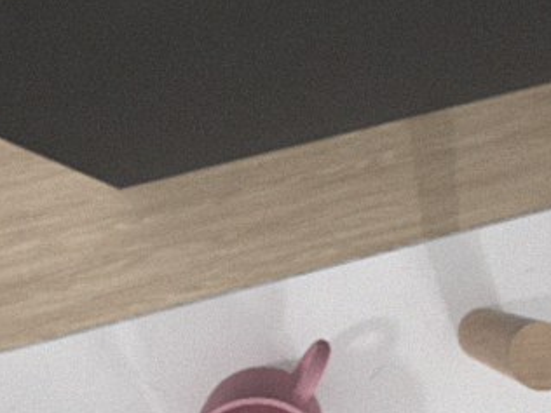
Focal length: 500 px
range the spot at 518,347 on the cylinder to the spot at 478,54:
0.78 m.
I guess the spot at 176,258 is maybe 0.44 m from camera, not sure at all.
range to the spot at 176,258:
1.27 m.
